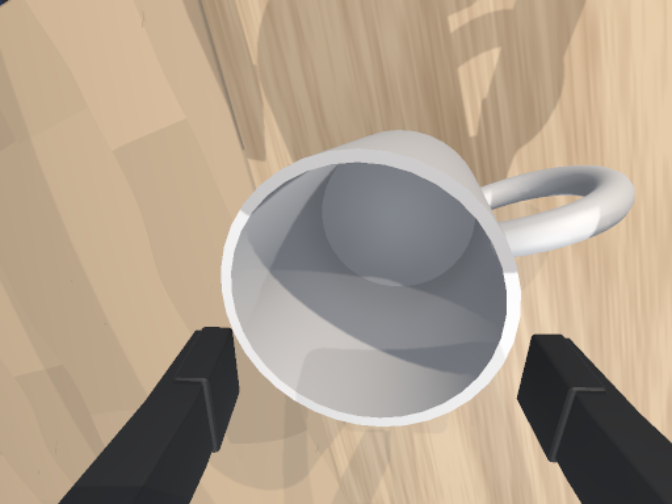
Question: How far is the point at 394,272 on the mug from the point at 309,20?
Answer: Close to 118 millimetres.

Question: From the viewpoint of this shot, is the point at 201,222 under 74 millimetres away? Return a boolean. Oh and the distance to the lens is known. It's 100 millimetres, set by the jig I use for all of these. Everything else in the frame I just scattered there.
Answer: false

